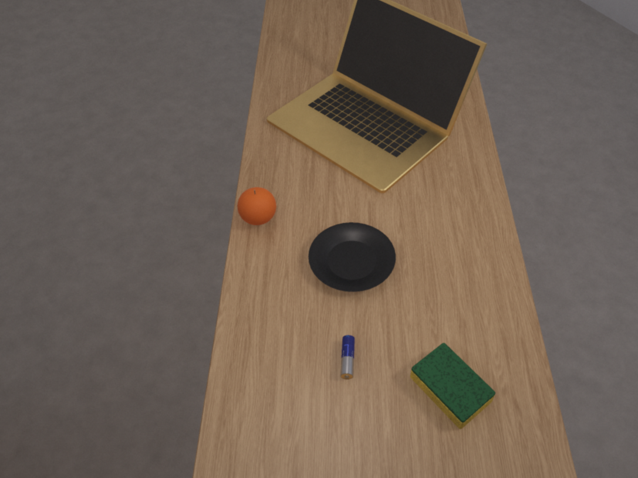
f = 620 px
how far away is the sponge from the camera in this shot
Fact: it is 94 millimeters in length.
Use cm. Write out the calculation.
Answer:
Real span ~ 9.4 cm (as stated)
Edges: (425, 356), (479, 412)
Apparent span = sqrt((479 - 425)**2 + (412 - 356)**2) = 78 px
Distance from the camera = focal length * real span / apparent span = 620 * 9.4 / 78 = 74.7 cm
